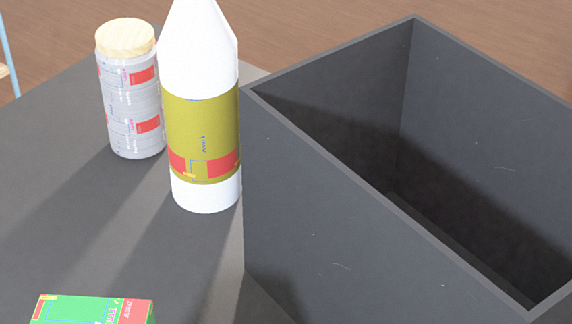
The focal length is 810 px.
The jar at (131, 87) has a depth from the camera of 85.8 centimeters.
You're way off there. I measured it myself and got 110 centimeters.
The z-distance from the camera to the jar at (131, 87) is 110 centimeters.
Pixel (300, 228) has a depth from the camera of 86.2 centimeters.
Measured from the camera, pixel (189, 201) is 110 centimeters away.
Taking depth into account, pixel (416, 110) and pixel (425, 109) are 1.8 centimeters apart.
